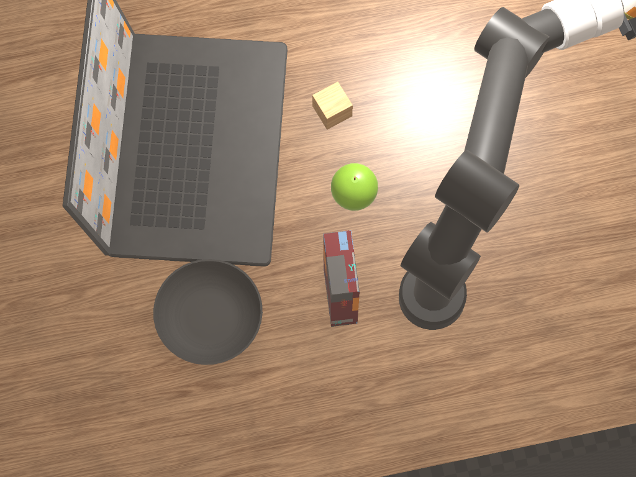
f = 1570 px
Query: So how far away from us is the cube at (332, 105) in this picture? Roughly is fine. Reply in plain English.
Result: Roughly 8 ft from the viewpoint.
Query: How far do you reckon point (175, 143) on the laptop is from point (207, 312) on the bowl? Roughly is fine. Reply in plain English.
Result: They're about 1 ft apart.
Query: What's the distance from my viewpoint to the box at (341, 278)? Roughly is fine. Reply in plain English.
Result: Somewhere near 7 ft.
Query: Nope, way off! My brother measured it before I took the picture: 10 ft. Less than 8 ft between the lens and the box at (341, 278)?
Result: no
